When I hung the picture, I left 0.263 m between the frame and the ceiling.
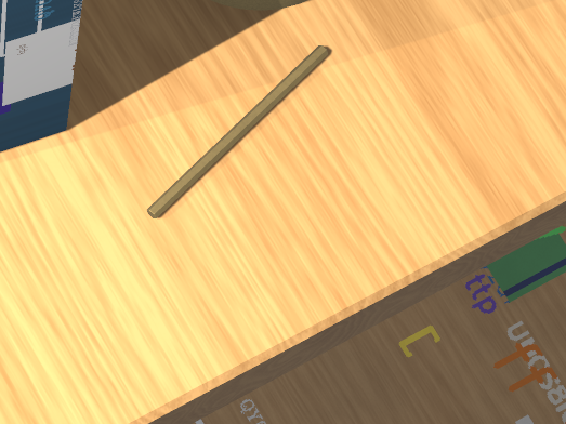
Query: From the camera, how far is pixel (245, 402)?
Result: 1.251 m or so.
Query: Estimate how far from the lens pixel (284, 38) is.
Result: It's roughly 0.645 m from the lens.
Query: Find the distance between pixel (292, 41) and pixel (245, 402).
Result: About 0.624 m apart.
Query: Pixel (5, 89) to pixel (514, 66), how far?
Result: About 0.149 m, straight-line.
